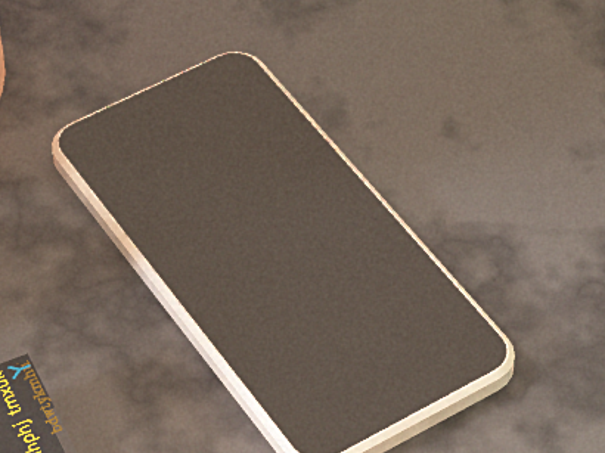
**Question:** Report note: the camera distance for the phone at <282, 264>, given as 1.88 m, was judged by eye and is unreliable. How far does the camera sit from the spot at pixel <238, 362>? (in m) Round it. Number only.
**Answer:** 0.62

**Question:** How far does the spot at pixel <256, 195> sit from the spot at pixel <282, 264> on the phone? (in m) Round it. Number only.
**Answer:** 0.03

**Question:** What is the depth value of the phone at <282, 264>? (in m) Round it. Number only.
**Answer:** 0.64

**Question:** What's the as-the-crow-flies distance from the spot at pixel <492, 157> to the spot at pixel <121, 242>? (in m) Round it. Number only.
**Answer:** 0.11

